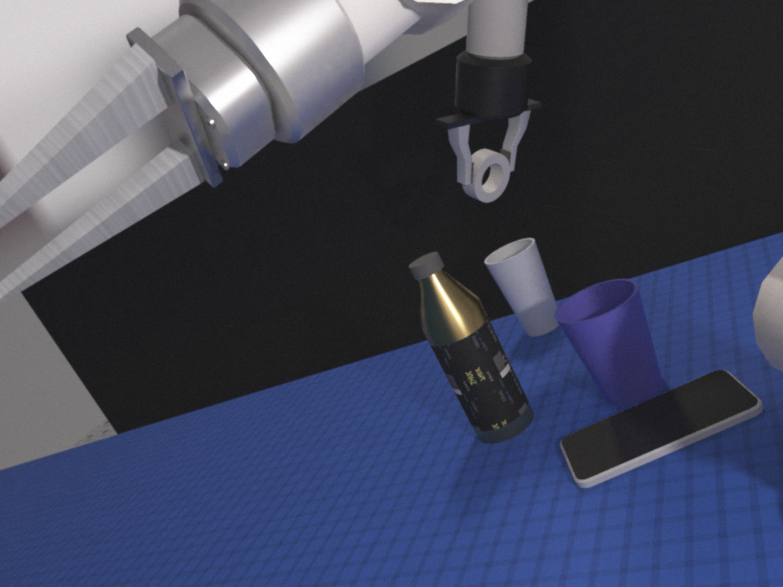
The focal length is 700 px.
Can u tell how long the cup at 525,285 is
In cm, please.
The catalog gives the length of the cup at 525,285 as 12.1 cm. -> 12.1 cm
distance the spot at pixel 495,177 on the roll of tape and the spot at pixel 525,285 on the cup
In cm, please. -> 14.4 cm
